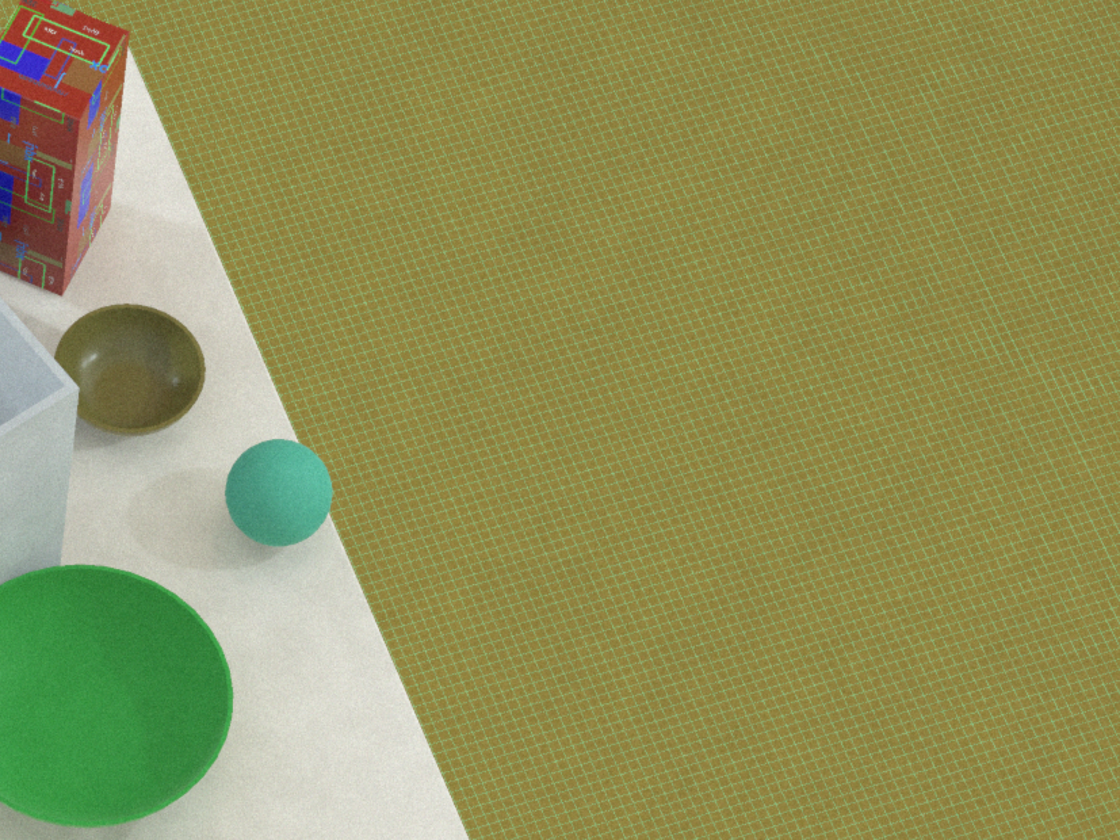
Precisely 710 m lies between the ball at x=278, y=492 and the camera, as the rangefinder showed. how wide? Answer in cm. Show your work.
710 m can't be right, so I'll go by the picture.
Depth ≈ 407.5 cm
Endpoints: (241, 530), (316, 455)
Size in the image = sqrt((316 - 241)^2 + (530 - 455)^2) = 106 px
Focal length ≈ 6600 px
Actual size = depth * size in the image / focal length = 407.5 * 106 / 6600 = 6.5 cm
